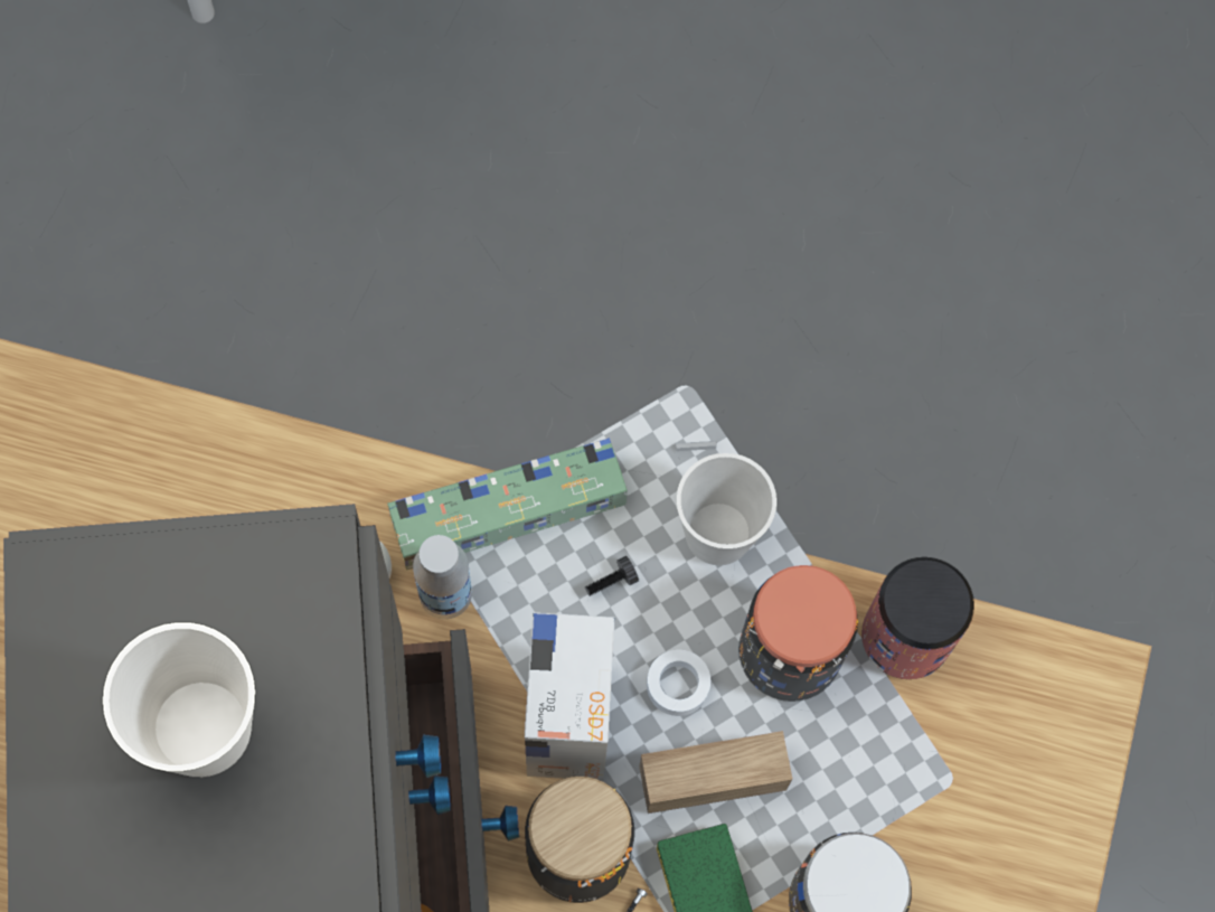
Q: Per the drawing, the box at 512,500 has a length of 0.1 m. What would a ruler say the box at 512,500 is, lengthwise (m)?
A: 0.1 m
